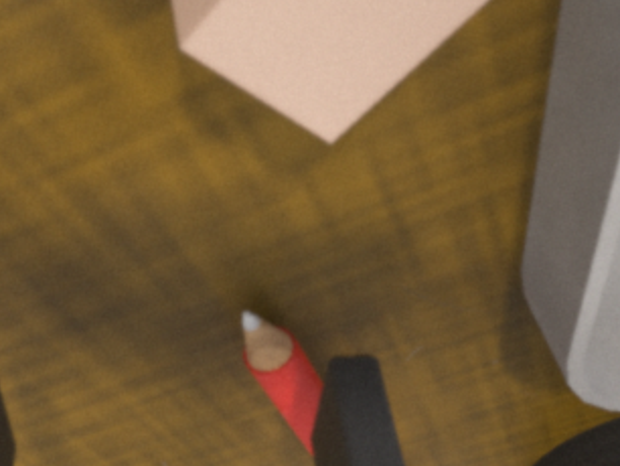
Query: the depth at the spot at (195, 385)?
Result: Close to 15.7 centimeters.
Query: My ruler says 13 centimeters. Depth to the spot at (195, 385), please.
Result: Based on your figure, 13 centimeters.
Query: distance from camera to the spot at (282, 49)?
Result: That's 6.6 centimeters.
